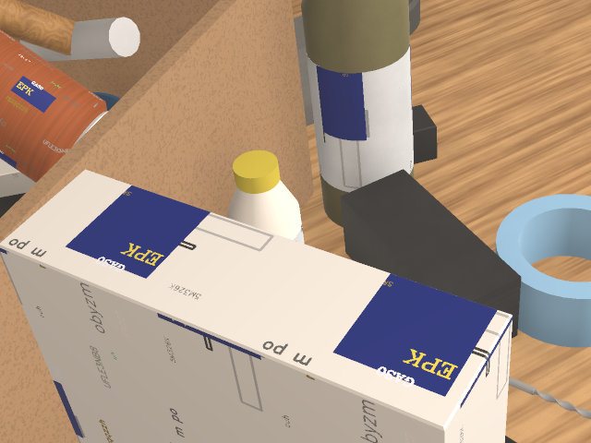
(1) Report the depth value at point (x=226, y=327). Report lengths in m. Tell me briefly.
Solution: In camera coordinates, point (x=226, y=327) has a depth of 0.334 meters.
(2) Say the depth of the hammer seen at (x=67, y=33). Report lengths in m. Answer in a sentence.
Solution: The distance between the lens and the hammer seen at (x=67, y=33) is 0.672 meters.
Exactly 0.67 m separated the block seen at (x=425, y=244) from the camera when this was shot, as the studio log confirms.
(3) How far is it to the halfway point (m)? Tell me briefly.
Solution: Going by the figure you gave, it's 0.335 meters.
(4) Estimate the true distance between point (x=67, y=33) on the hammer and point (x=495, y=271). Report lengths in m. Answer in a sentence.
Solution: The vector from point (x=67, y=33) on the hammer to point (x=495, y=271) has a length of 0.337 meters.
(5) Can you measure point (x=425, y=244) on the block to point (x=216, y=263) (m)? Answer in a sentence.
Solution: Going straight from point (x=425, y=244) on the block to point (x=216, y=263) covers 0.334 meters.
